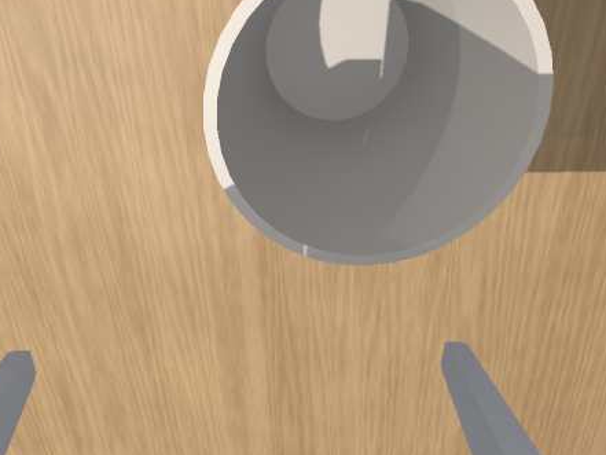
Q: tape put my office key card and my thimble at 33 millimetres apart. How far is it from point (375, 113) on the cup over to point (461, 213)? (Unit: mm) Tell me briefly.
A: I'd say 66 millimetres.
